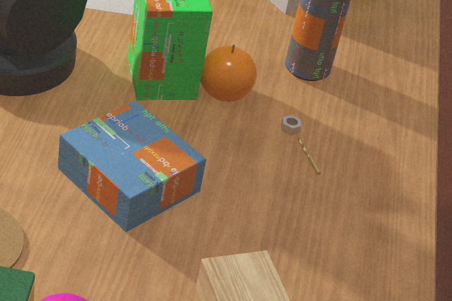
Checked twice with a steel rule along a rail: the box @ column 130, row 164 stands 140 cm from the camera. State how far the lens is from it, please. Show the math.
Distance from the camera ≈ 140.0 cm (as stated)
Answer: 140.0 cm
